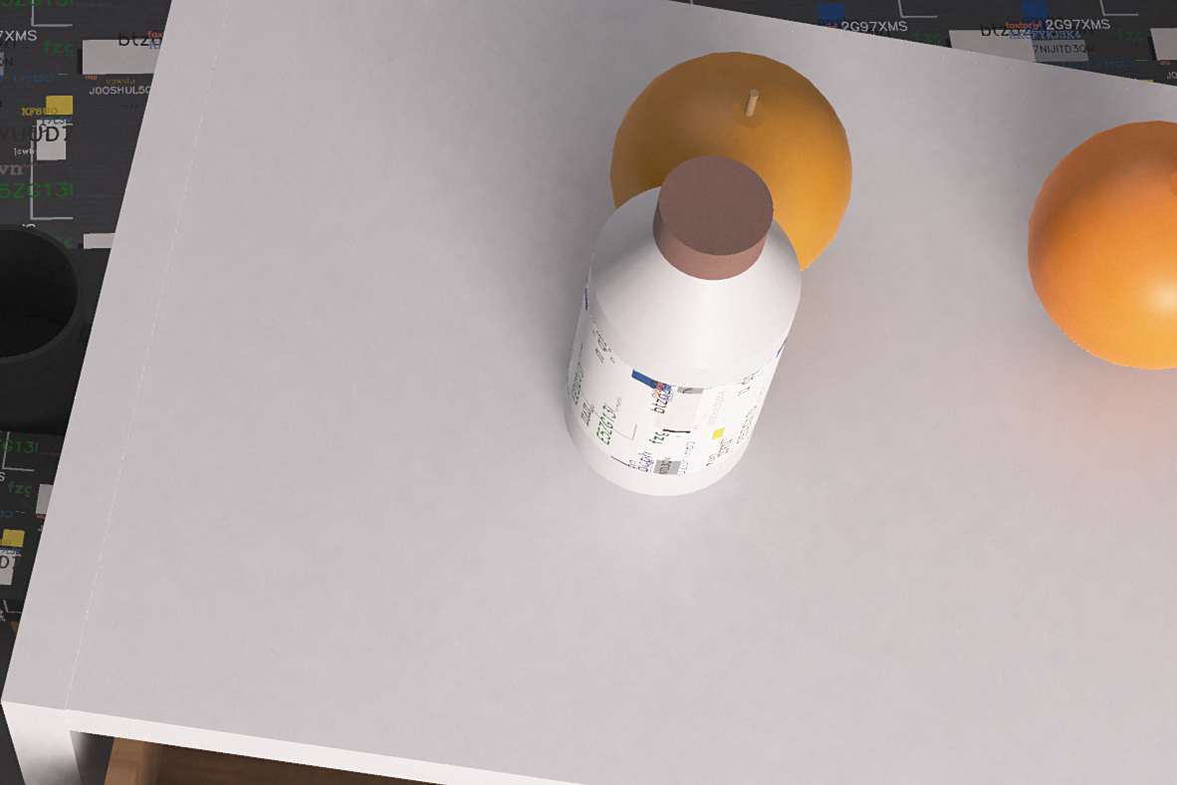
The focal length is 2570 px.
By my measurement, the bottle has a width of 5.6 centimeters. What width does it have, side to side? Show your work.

True size ≈ 5.6 cm (from the question)
There's nothing to calculate: the width is 5.6 cm.
